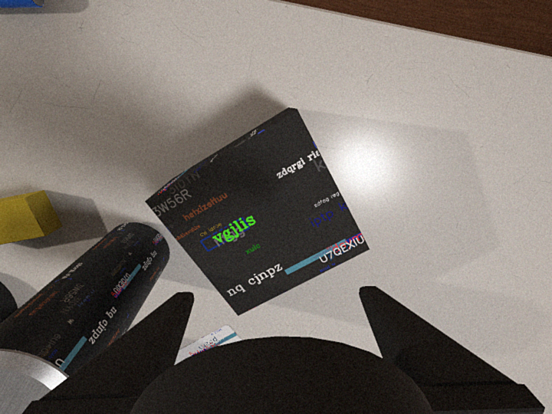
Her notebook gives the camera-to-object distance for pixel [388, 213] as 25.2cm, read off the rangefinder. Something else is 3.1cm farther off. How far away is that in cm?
28.3cm
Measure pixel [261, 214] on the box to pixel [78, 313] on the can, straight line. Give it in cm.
around 11.3cm
